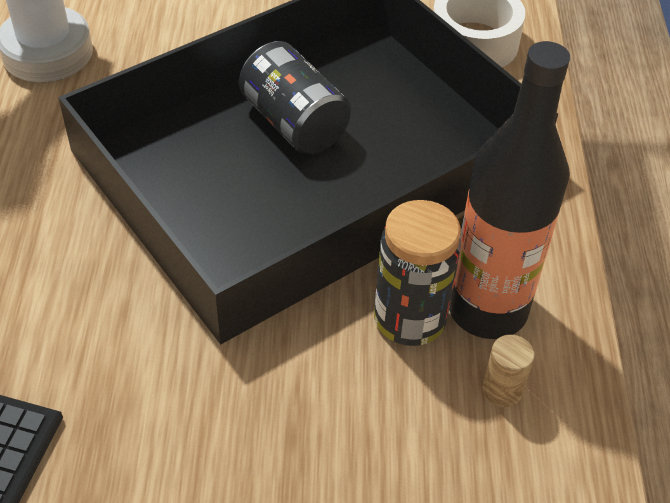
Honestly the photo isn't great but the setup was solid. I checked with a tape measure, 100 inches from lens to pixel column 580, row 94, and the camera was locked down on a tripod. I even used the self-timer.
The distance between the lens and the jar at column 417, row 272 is 36.8 inches.
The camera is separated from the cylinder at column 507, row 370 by 37.1 inches.
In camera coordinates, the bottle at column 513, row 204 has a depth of 34.9 inches.
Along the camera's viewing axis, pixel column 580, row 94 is 100 inches out.
